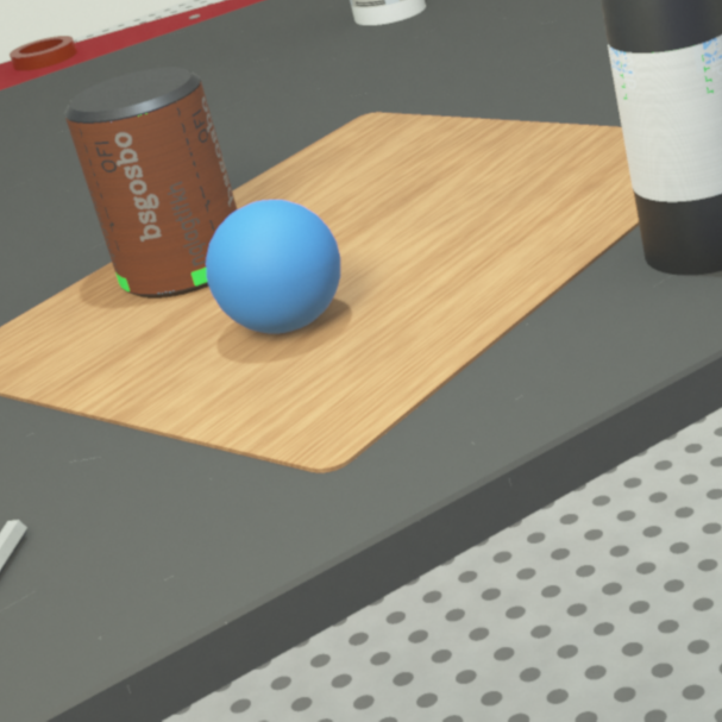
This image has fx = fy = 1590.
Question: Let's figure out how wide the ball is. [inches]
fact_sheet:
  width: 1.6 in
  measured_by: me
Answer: 1.6 in

